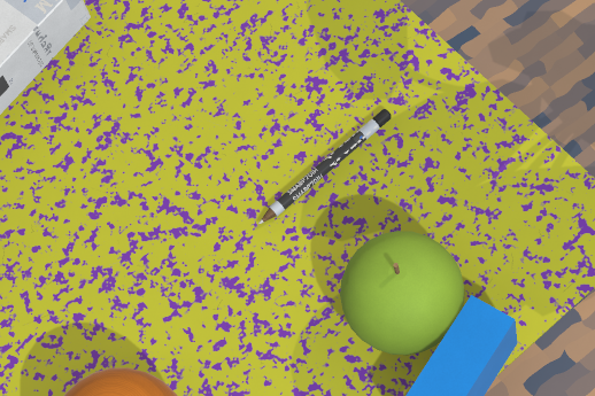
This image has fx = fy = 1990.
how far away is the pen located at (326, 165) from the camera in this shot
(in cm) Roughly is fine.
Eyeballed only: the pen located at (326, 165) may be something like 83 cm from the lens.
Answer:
113 cm.
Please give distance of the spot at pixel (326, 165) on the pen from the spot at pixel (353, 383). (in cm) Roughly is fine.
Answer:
13 cm.
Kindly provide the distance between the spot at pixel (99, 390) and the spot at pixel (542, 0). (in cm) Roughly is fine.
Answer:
35 cm.
